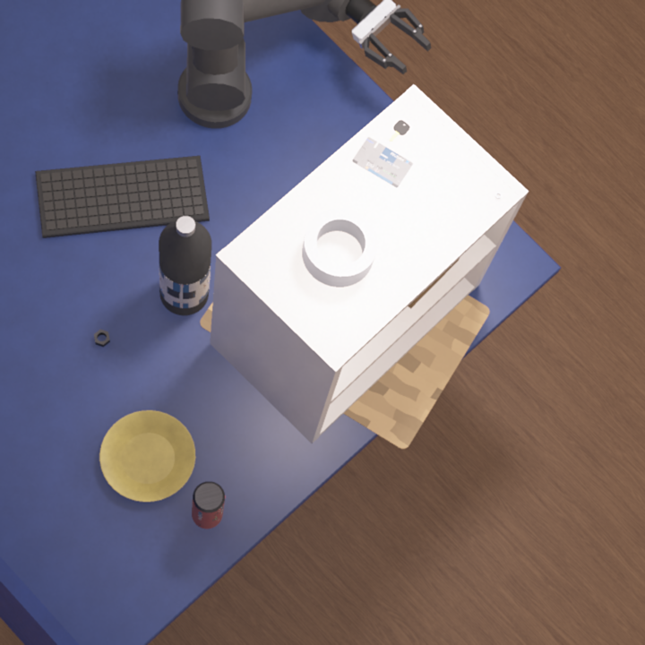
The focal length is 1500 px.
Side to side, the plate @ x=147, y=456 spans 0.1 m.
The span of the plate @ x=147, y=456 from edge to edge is 0.1 m.
